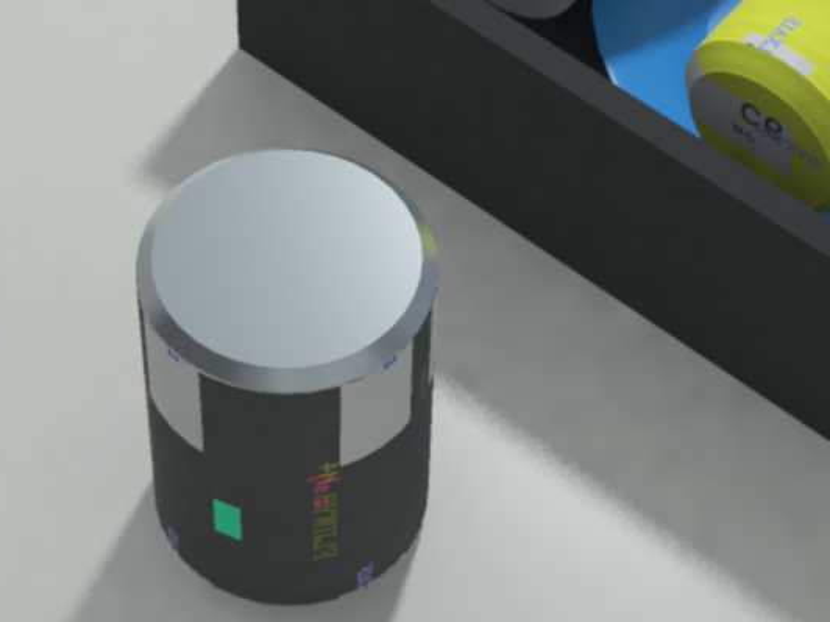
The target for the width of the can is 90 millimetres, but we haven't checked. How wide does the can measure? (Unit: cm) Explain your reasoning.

Depth ≈ 79.2 cm
Edges: (144, 377), (432, 377)
Size in the image = 432 - 144 = 288 px
Focal length ≈ 3180 px
Actual size = depth · size in the image / focal length = 79.2 · 288 / 3180 = 7.2 cm
